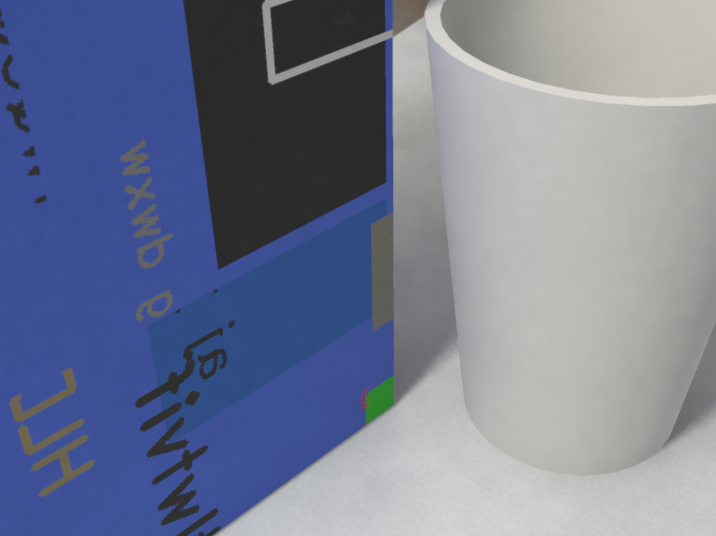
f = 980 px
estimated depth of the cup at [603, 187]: 0.167 m
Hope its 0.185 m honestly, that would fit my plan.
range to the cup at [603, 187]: 0.167 m
